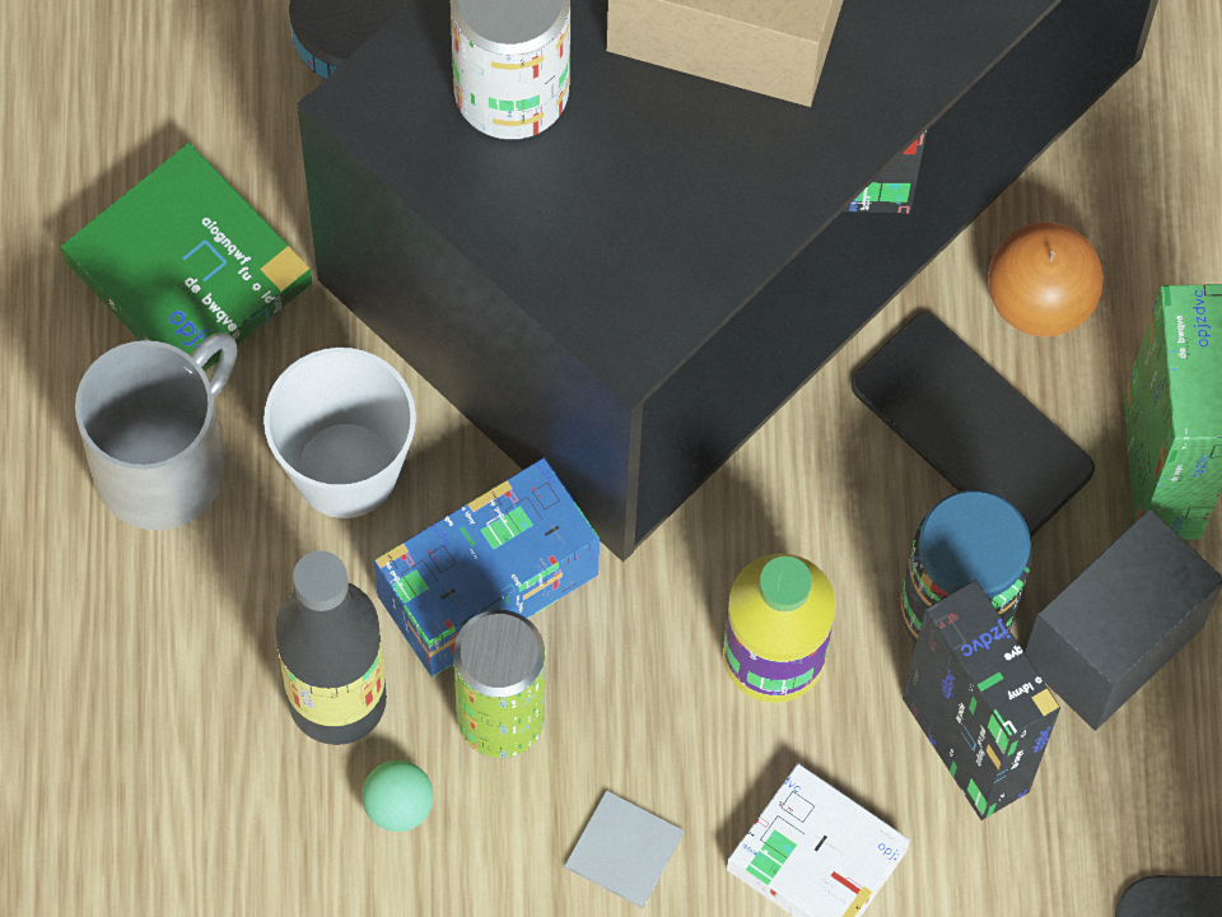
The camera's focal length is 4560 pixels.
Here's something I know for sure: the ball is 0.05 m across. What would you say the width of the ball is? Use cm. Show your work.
True span = 5.0 cm, as given
No estimate is needed, so the answer is 5.0 cm.
